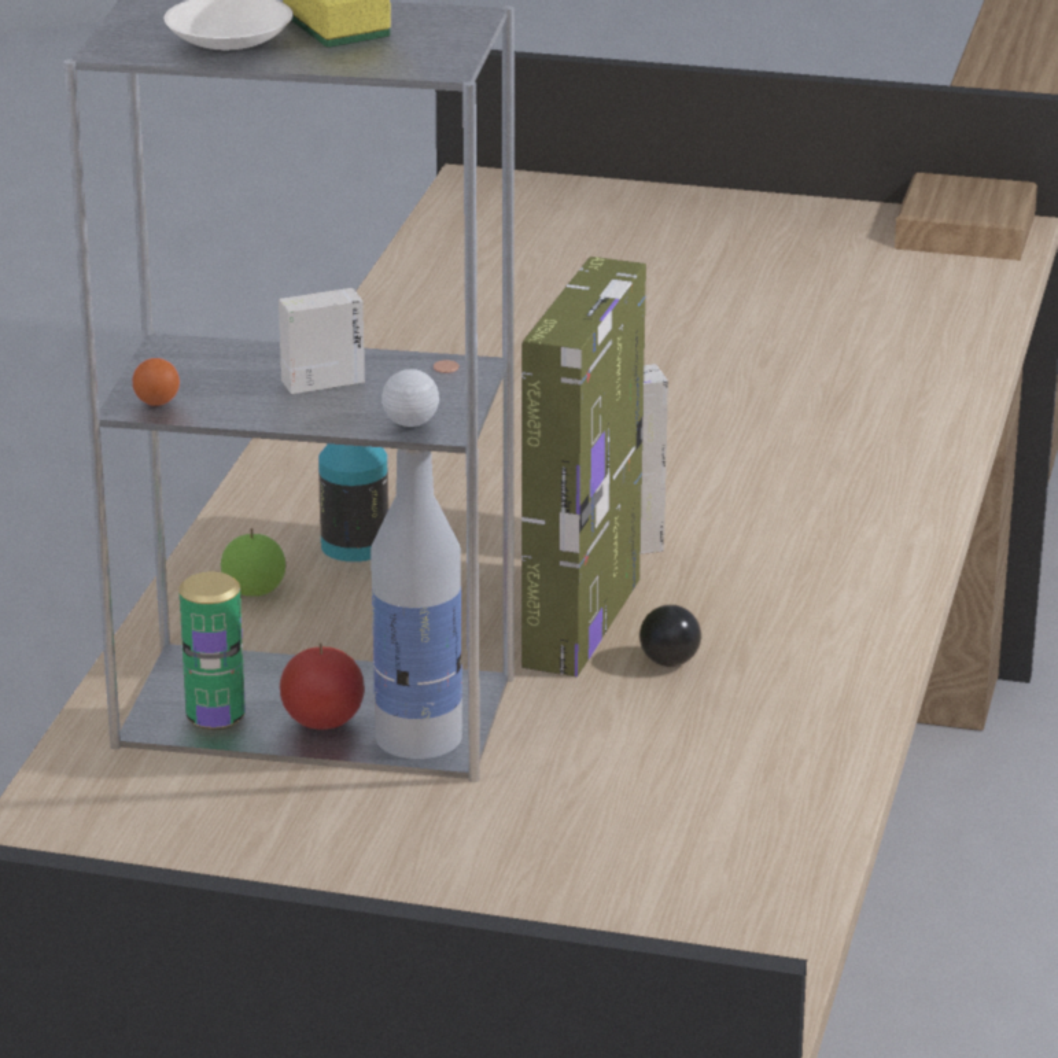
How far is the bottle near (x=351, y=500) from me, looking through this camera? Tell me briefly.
Looks like 3.36 metres.
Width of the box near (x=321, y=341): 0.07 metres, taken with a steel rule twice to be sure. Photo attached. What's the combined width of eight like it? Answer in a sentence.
That comes to 0.56 metres.
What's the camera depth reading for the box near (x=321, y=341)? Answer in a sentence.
The depth is 2.92 metres.
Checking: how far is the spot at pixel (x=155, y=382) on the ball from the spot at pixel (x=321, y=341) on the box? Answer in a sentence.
It comes to 0.14 metres.
